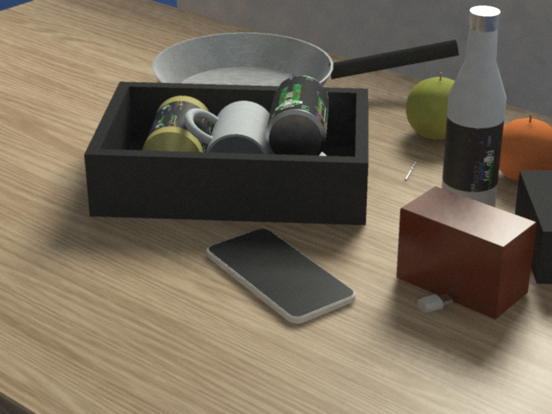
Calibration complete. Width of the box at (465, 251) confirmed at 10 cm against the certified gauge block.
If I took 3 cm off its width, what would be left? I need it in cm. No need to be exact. 7
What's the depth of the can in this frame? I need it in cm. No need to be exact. 94
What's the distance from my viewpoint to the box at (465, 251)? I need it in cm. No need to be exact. 81
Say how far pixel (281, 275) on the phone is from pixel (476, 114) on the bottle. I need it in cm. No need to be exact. 20
